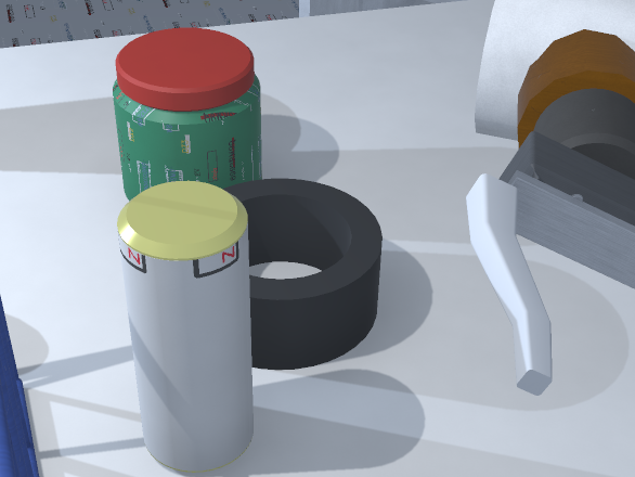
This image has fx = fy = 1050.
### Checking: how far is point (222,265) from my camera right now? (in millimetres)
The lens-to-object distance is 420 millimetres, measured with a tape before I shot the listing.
420 millimetres.

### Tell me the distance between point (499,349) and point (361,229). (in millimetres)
99 millimetres.

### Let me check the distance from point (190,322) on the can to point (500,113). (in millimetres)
197 millimetres.

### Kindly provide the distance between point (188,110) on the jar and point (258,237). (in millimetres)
82 millimetres.

